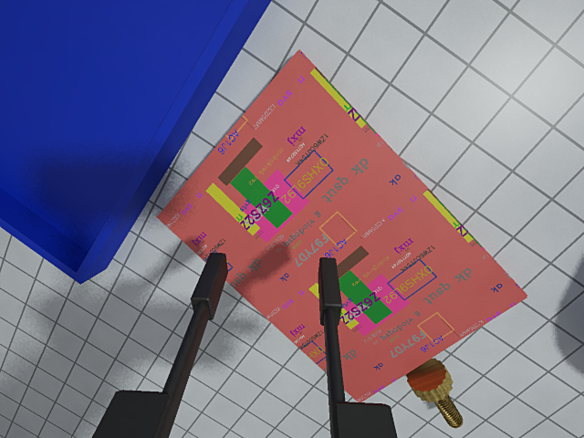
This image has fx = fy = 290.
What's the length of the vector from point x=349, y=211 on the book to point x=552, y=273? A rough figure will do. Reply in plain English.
Around 12 centimeters, point to point.
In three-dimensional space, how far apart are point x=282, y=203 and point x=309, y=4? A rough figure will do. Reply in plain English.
Somewhere around 10 centimeters.
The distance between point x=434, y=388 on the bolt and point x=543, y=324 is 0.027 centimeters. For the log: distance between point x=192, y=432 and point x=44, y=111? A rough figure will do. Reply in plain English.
Looks like 25 centimeters.
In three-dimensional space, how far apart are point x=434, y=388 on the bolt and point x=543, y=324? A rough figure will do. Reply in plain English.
I think there's been a mix-up: it looks like 7 centimeters, not 0.027 centimeters.
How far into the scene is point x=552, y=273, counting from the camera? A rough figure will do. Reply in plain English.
I'd estimate 16 centimeters.
